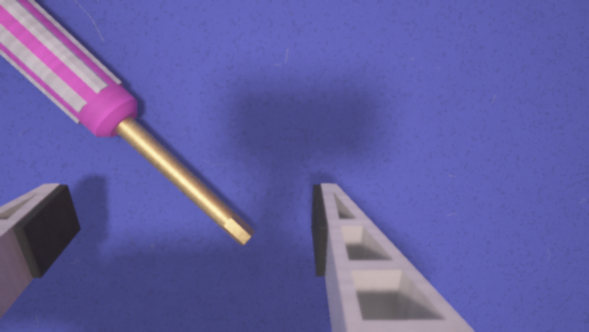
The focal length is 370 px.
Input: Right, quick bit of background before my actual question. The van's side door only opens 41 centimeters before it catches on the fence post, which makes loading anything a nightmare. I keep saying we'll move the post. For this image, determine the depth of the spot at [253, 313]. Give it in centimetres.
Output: 14.7 centimeters
